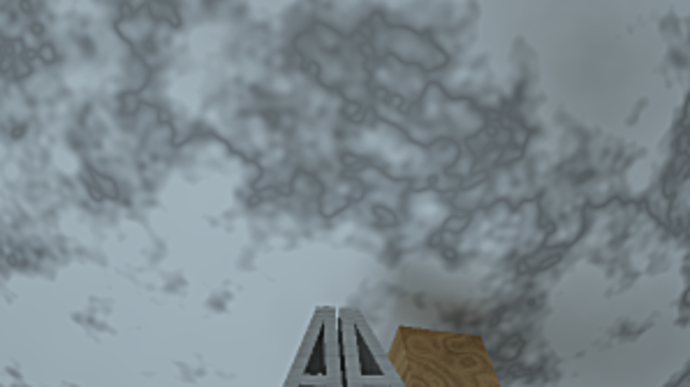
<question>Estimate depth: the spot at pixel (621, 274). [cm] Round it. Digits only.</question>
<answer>18</answer>
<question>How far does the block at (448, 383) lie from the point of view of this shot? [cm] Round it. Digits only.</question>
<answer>16</answer>
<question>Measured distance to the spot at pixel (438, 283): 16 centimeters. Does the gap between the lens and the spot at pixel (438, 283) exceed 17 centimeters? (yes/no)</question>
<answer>No</answer>
